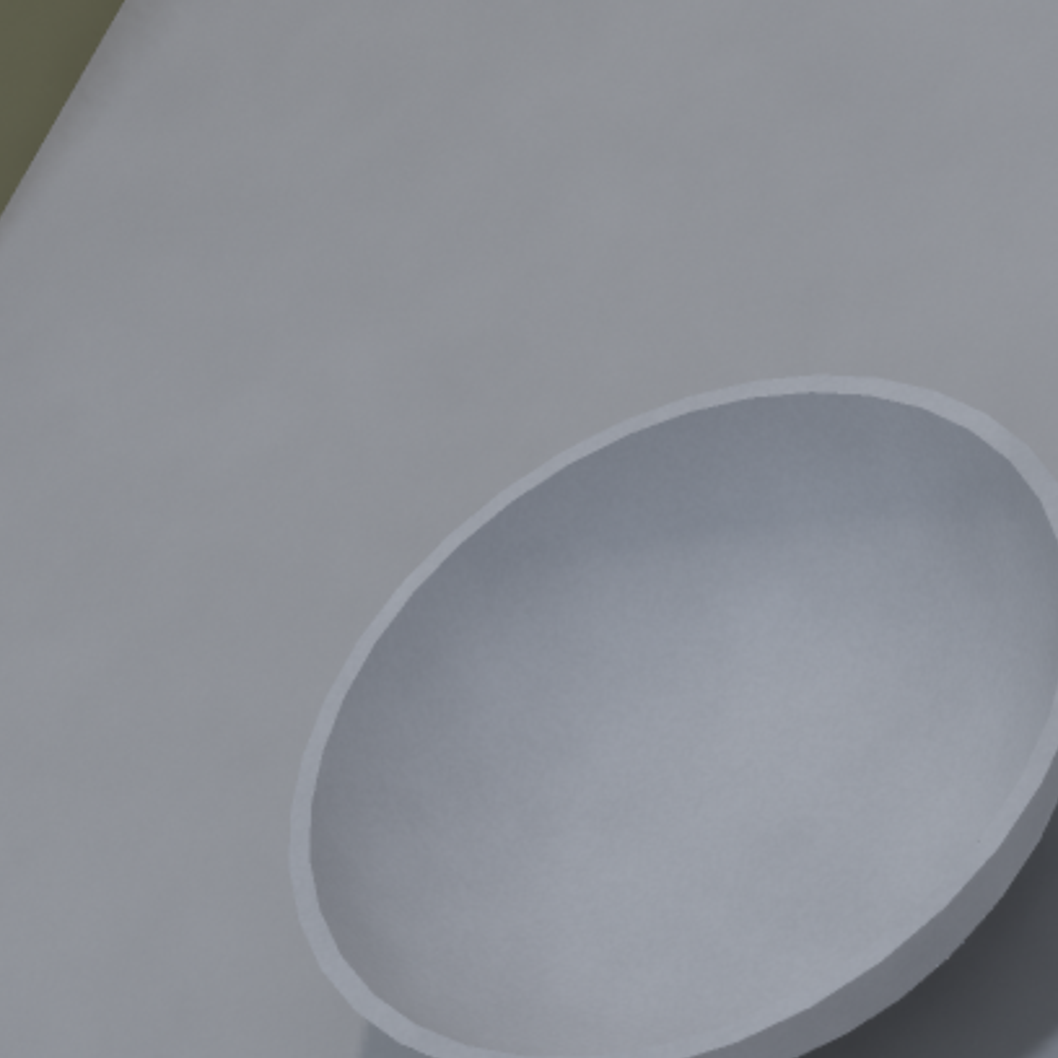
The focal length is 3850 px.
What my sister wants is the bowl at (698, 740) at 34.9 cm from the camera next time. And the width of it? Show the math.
Distance ~ 47.5 cm
Edges: (370, 1020), (1039, 462)
Apparent span = sqrt((1039 - 370)**2 + (1020 - 462)**2) = 871 px
Physical span = distance * apparent span / focal length = 47.5 * 871 / 3850 = 10.7 cm
